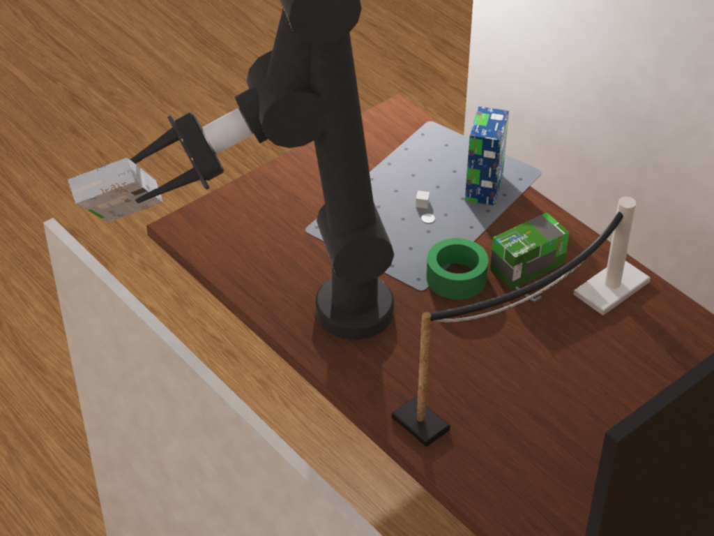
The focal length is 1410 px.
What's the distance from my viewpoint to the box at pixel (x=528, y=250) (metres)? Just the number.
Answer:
2.48
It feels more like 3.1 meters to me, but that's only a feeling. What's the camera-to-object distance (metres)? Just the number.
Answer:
2.48
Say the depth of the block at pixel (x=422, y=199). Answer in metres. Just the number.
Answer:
2.66
